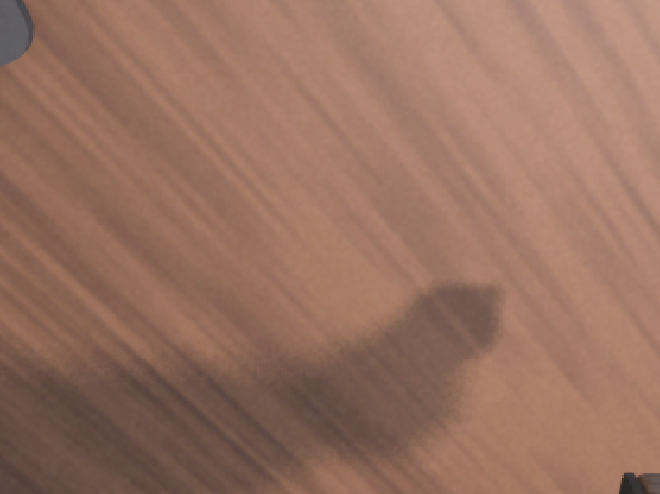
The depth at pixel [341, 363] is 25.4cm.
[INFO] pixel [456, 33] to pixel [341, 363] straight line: 10.9cm
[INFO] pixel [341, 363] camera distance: 25.4cm
